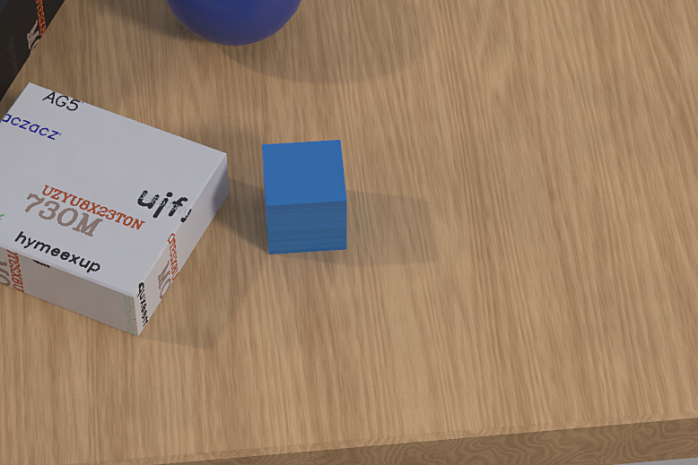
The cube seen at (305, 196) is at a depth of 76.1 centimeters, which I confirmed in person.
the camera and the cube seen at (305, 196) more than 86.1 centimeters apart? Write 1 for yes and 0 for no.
0
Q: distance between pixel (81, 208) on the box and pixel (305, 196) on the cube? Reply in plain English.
Taking depth into account, pixel (81, 208) on the box and pixel (305, 196) on the cube are 6.9 centimeters apart.
